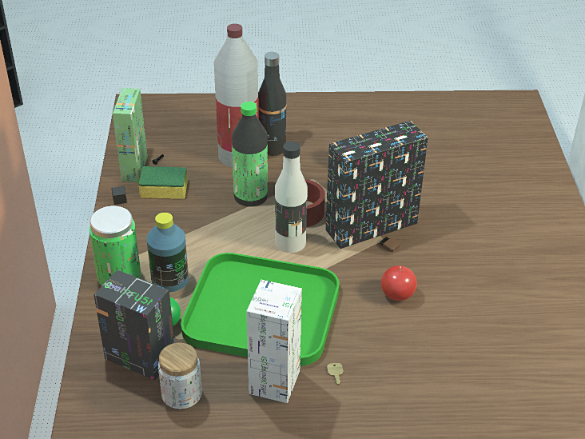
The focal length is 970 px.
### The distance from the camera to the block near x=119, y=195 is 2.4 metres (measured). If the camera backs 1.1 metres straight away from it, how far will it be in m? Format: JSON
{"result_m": 3.5}

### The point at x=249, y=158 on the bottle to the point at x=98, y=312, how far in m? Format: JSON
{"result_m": 0.58}

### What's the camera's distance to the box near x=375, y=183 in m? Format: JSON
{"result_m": 2.22}

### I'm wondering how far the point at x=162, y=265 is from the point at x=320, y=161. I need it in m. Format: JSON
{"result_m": 0.61}

